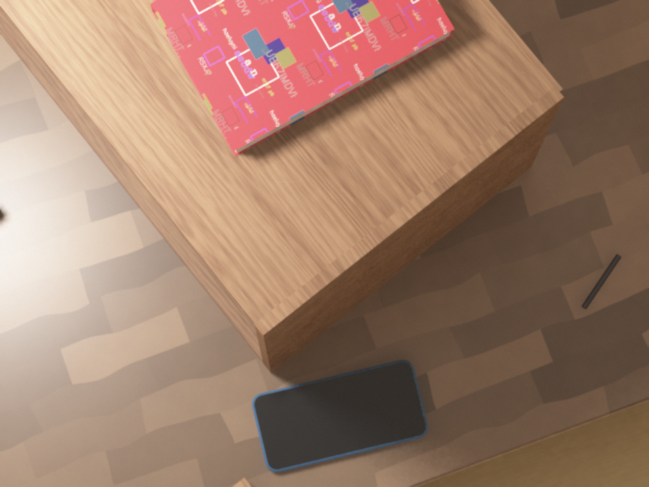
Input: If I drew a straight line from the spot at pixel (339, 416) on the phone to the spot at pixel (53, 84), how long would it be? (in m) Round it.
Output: 0.4
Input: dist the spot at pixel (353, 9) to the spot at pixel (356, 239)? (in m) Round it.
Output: 0.2
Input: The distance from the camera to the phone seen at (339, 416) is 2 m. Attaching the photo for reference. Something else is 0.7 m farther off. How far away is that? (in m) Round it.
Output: 2.7
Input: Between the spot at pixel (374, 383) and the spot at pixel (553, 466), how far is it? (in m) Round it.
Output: 0.7
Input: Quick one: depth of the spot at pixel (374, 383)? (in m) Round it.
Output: 2
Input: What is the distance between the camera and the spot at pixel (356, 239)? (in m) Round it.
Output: 1.8
